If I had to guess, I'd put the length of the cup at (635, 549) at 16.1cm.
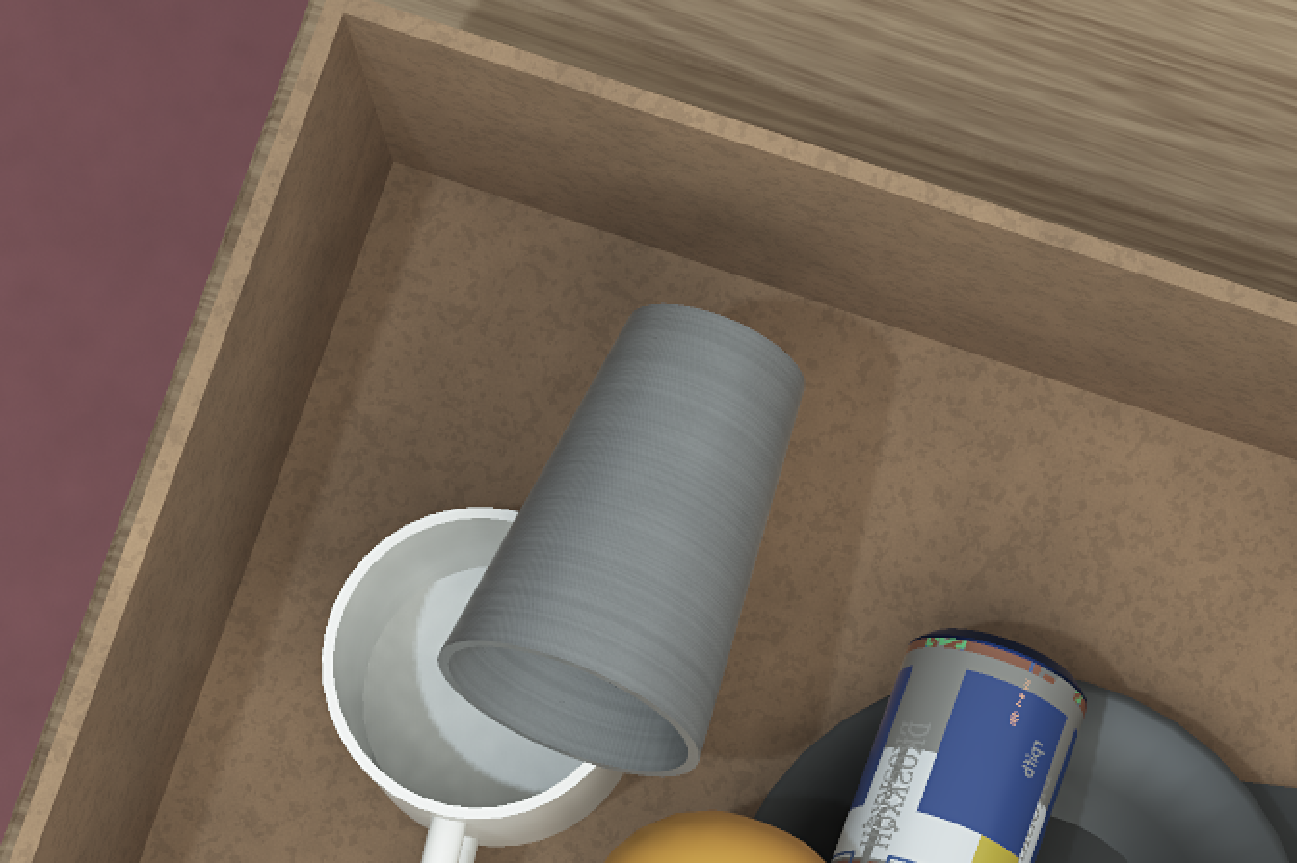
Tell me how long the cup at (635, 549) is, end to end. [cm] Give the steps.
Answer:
Distance ~ 114.5 cm
Edges: (554, 749), (701, 311)
Apparent span = sqrt((701 - 554)**2 + (749 - 311)**2) = 462 px
Focal length ~ 4280 px
Real span = distance * apparent span / focal length = 114.5 * 462 / 4280 = 12.4 cm
